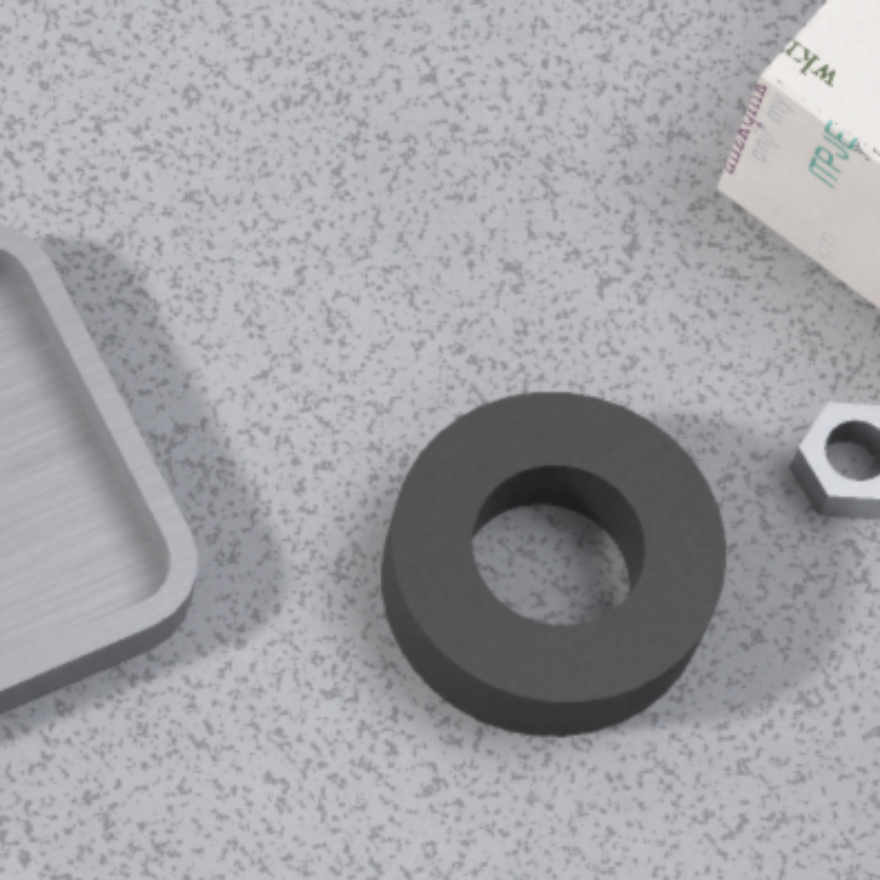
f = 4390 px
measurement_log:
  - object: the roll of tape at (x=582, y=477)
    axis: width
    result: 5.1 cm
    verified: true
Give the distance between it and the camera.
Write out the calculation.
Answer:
Physical size ~ 5.1 cm (from the question)
Edges: (395, 512), (712, 618)
Size in pixels = sqrt((712 - 395)**2 + (618 - 512)**2) = 334 px
Distance from the camera = focal length * physical size / size in pixels = 4390 * 5.1 / 334 = 67.0 cm
